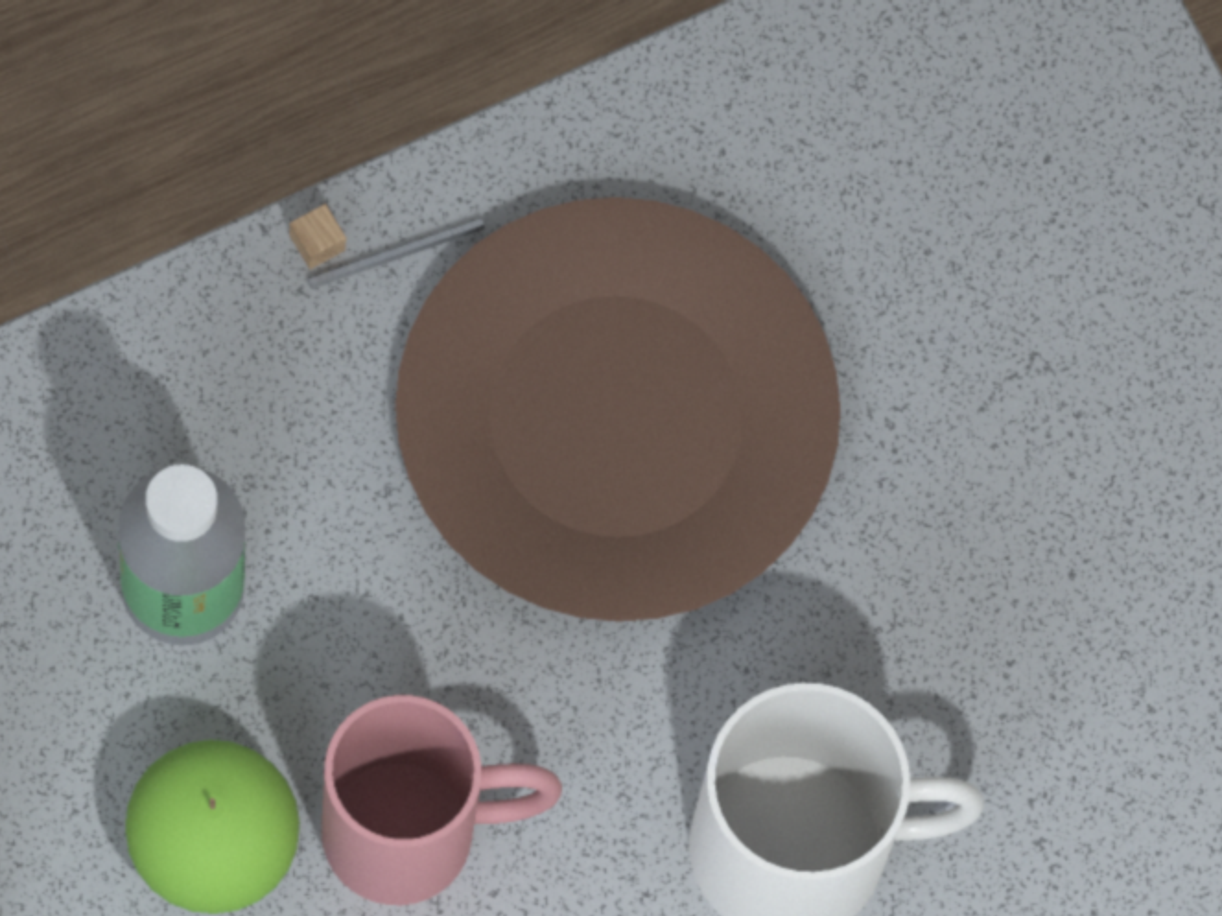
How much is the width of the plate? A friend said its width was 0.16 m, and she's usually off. 0.2 m
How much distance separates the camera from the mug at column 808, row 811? 3.01 m
